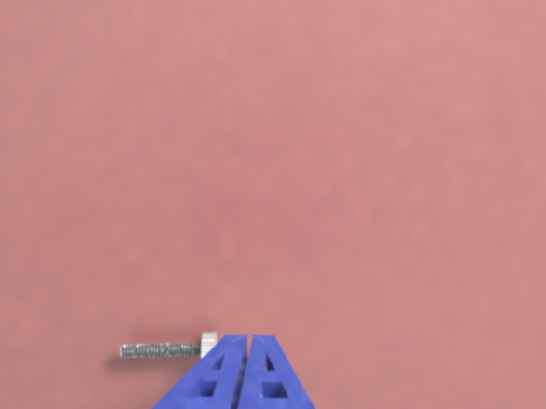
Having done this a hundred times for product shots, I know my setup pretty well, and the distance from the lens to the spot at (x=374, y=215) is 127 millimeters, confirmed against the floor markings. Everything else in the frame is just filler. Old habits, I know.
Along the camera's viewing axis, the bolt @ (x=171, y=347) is 133 millimeters out.
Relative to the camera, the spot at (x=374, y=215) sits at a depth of 127 millimeters.
